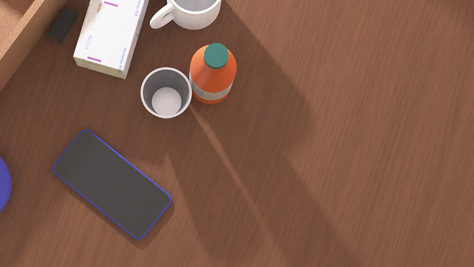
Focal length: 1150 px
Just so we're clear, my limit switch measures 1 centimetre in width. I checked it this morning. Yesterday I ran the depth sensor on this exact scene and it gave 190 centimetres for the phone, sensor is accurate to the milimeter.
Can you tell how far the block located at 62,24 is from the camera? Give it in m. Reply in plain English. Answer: 1.92 m from the camera.
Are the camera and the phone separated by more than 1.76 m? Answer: Yes
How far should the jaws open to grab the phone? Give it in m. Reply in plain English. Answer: 0.09 m wide.
